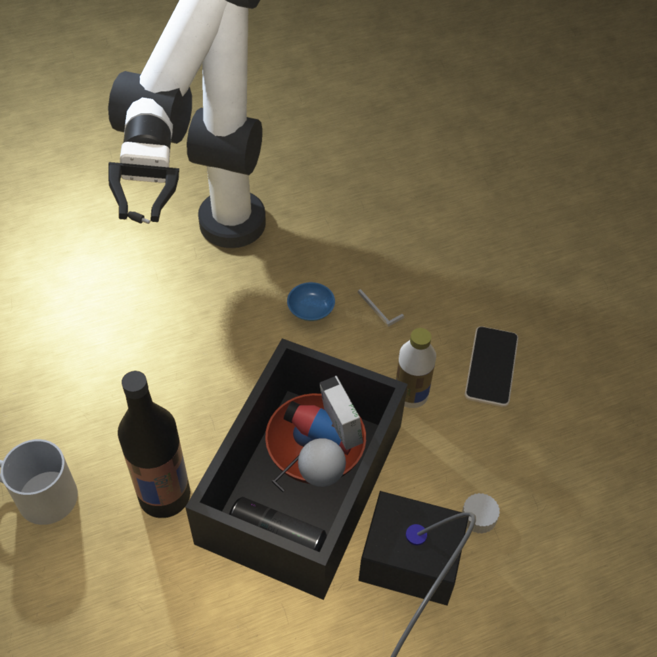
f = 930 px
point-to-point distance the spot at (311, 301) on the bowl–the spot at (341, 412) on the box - 34.6 cm.
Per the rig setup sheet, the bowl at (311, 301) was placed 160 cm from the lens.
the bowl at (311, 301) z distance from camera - 160 cm.
